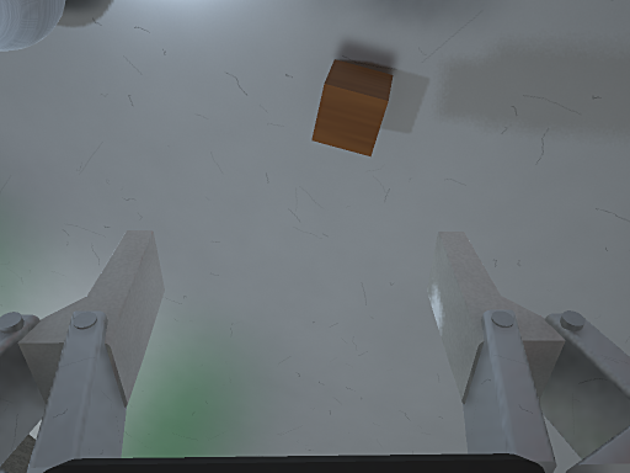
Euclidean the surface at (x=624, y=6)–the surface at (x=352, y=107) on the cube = 112 mm
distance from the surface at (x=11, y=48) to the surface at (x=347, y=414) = 335 mm
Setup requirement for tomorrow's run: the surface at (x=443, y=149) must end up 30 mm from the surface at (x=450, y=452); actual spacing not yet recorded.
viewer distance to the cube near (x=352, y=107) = 219 mm
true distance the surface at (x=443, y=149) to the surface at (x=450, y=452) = 281 mm
